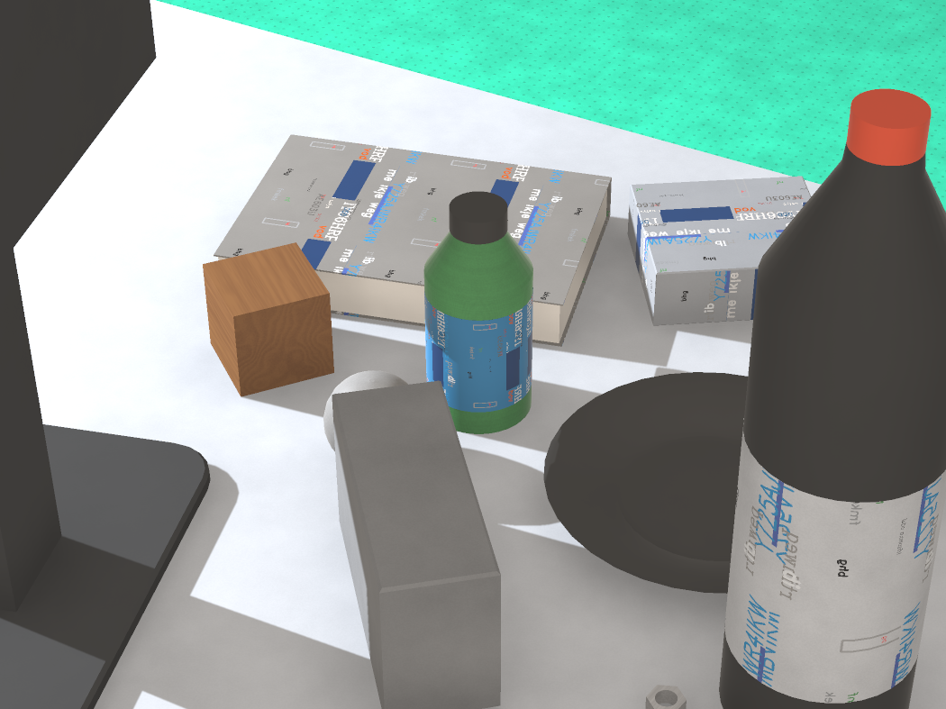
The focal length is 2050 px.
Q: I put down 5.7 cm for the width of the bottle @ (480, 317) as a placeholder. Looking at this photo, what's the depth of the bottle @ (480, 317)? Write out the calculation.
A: Actual size ≈ 5.6 cm
Endpoints: (424, 312), (532, 312)
Size in the image = 532 - 424 = 108 px
Depth = focal length · actual size / size in the image = 2050 · 5.6 / 108 = 106.3 cm
